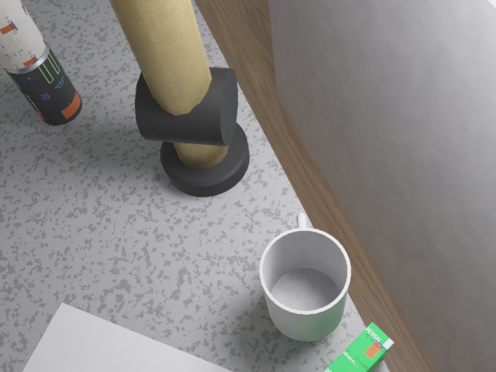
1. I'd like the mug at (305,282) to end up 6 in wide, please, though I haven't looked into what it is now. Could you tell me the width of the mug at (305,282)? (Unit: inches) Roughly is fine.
The true width of the mug at (305,282) is 4 in.
